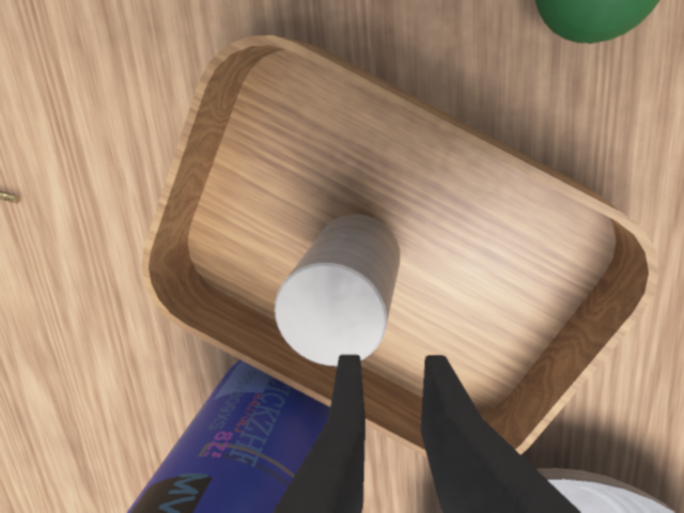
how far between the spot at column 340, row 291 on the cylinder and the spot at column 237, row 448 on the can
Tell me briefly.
3 inches or so.
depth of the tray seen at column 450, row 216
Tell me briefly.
I'd say 8 inches.
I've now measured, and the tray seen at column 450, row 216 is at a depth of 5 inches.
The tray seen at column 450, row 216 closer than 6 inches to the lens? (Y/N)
Y
